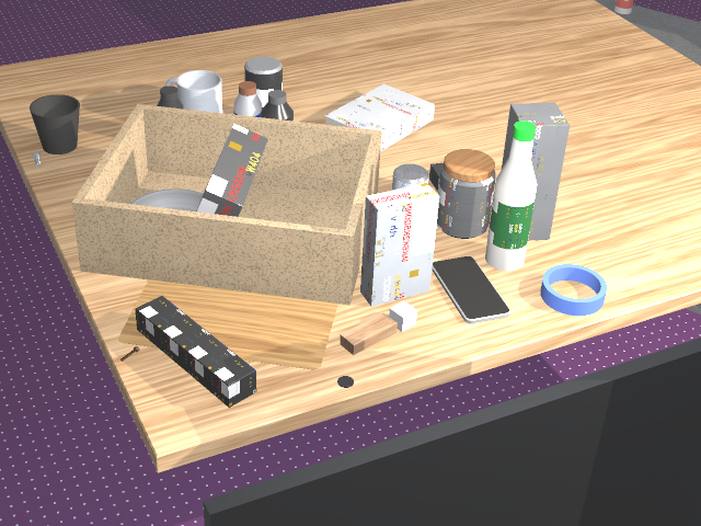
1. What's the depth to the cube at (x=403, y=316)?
~151cm
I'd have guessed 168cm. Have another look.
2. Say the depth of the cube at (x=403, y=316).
~151cm
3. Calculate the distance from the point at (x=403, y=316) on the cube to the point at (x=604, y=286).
~31cm
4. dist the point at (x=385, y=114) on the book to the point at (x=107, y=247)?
~62cm
